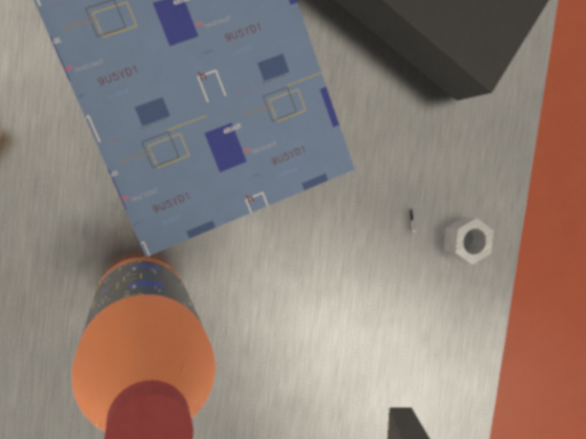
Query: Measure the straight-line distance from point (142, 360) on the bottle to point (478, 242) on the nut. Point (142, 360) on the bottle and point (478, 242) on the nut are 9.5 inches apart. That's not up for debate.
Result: 9.5 inches.
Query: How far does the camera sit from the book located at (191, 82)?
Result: 10.6 inches.
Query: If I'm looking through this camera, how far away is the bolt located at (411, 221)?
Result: 12.6 inches.
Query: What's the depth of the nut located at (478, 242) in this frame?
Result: 13.1 inches.
